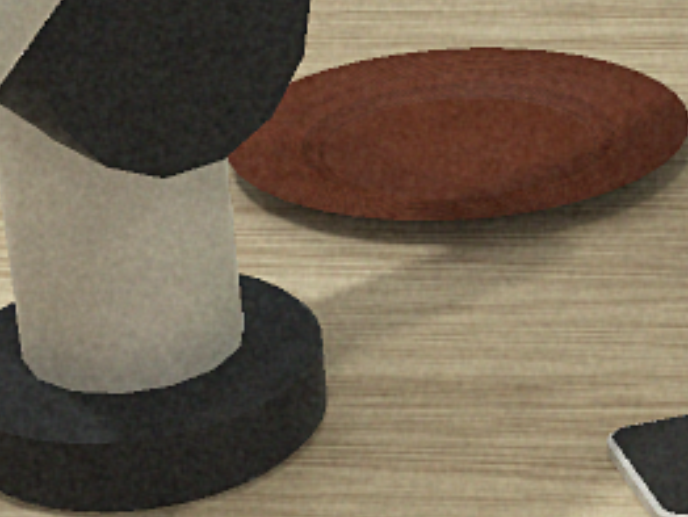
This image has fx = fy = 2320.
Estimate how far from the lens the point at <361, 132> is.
The distance between the lens and the point at <361, 132> is 1171 mm.

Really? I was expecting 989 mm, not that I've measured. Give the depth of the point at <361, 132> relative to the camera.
The depth of the point at <361, 132> is 1171 mm.

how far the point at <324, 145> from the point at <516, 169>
The 3D distance between the point at <324, 145> and the point at <516, 169> comes to 103 mm.

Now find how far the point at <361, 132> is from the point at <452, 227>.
The direct distance between the point at <452, 227> and the point at <361, 132> works out to 123 mm.

